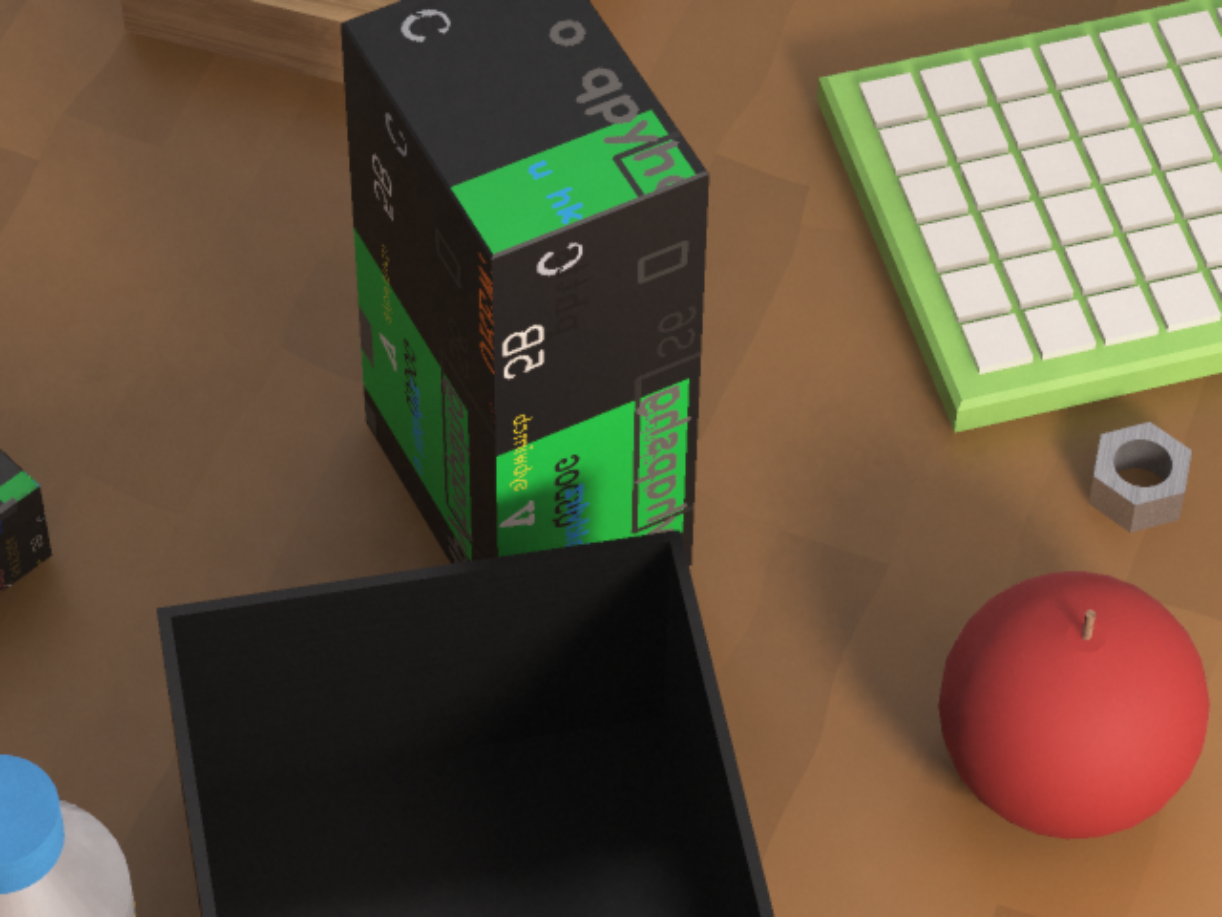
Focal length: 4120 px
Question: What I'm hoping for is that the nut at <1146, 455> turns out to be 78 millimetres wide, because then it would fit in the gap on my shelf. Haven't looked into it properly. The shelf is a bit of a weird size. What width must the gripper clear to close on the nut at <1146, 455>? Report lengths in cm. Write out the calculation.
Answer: Distance from the camera ≈ 114.8 cm
Edge pixels: (1094, 469), (1185, 485)
Apparent size = √((1185 - 1094)² + (485 - 469)²) = 92 px
Physical size = distance from the camera × apparent size / focal length = 114.8 × 92 / 4120 = 2.6 cm
